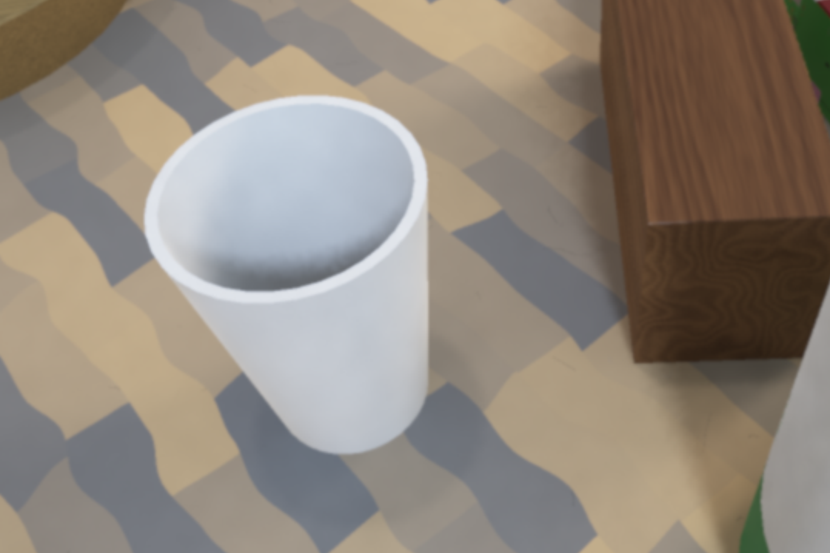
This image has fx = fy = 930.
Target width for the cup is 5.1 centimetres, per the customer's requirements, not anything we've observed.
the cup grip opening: 6.5 centimetres
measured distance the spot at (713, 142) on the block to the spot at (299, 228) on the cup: 12.2 centimetres
